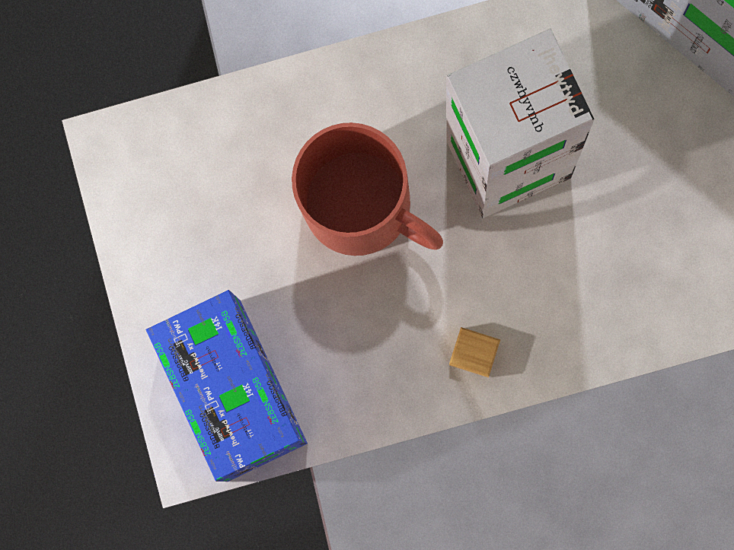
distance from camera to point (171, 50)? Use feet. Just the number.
7.8
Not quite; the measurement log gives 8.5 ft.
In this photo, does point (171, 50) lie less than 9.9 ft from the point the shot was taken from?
yes
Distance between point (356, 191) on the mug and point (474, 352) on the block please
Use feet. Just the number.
0.6
